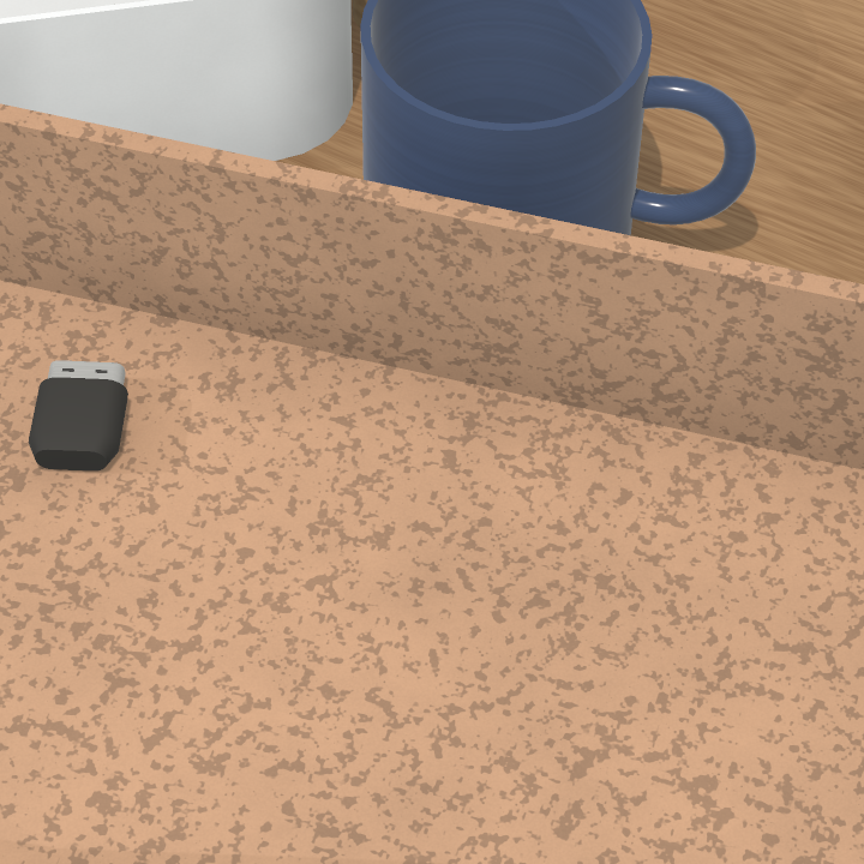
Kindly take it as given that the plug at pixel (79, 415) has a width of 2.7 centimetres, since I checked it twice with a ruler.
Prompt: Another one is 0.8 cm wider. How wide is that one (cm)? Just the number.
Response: 3.5

